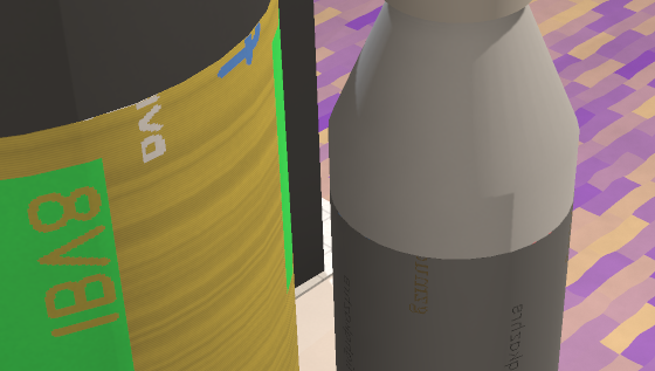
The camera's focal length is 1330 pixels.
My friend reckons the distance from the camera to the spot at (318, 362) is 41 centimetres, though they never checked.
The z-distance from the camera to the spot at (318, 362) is 36.2 centimetres.
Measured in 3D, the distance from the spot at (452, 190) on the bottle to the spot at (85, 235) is 8.6 centimetres.
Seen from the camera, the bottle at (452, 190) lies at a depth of 24.9 centimetres.
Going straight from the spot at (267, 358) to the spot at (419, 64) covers 6.1 centimetres.
